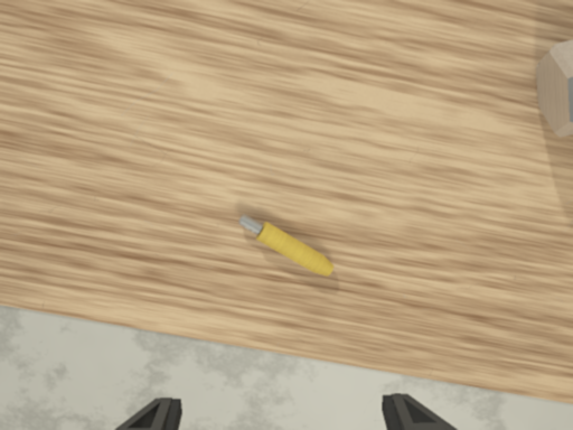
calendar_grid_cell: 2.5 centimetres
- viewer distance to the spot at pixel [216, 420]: 29 centimetres.
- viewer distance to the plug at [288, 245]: 24 centimetres.
